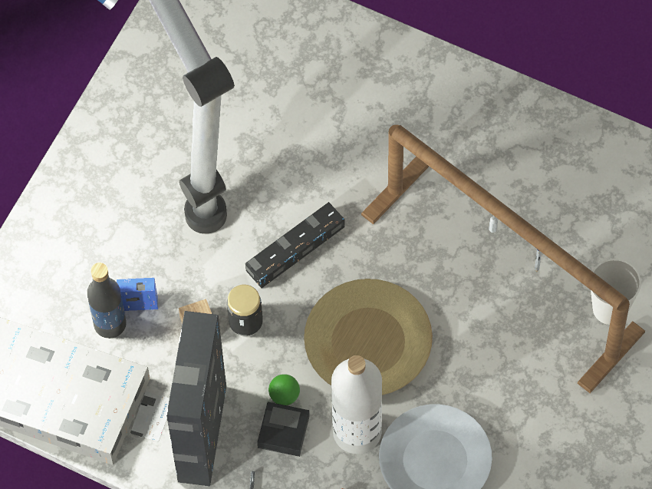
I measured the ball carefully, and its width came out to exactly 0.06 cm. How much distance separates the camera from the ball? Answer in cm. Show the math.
0.06 cm can't be right, so I'll go by the picture.
Real size ≈ 5.5 cm
Endpoints: (268, 389), (299, 389)
Size in pixels = 299 - 268 = 31 px
Focal length ≈ 2860 px
Depth = focal length * real size / size in pixels = 2860 * 5.5 / 31 = 507.4 cm
